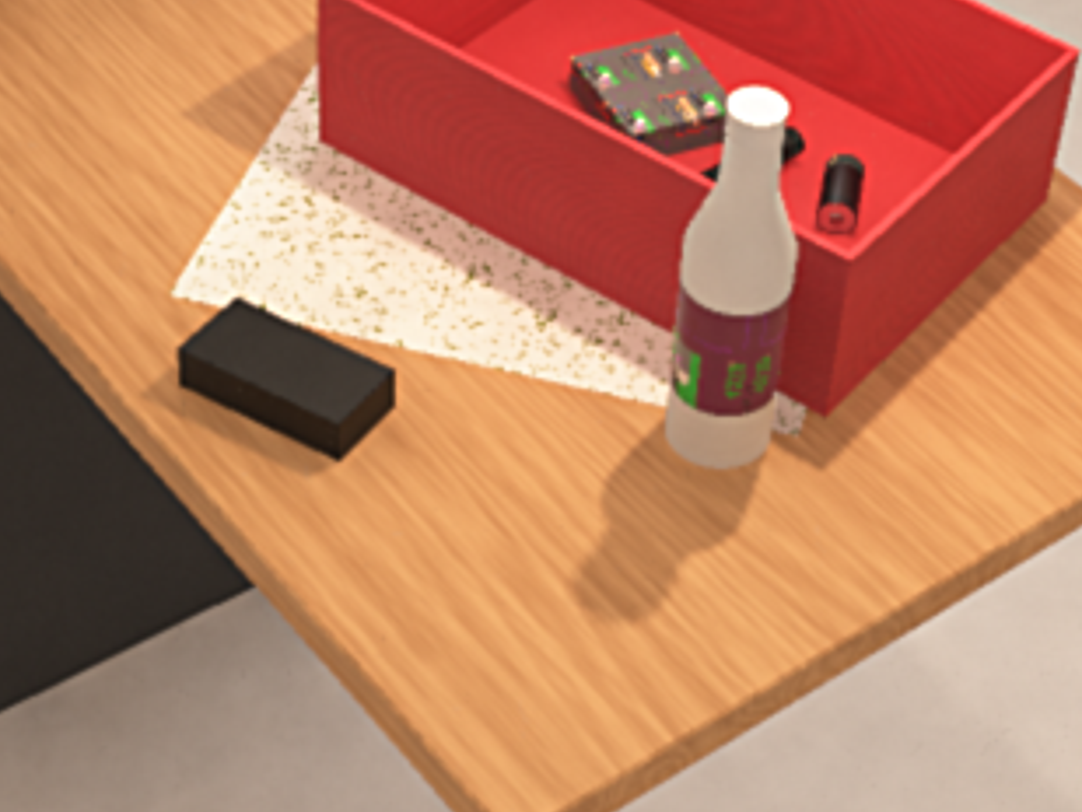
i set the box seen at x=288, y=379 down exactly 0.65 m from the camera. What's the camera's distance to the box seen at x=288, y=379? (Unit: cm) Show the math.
Depth ≈ 65.0 cm (your figure)
No estimate is needed, so the answer is 65.0 cm.
